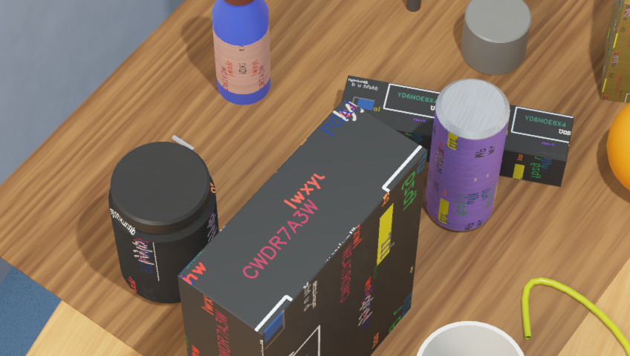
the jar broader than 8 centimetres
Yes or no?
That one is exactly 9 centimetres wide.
Yes
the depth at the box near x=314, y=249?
127.9 centimetres
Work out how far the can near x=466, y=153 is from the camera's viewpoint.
147.7 centimetres
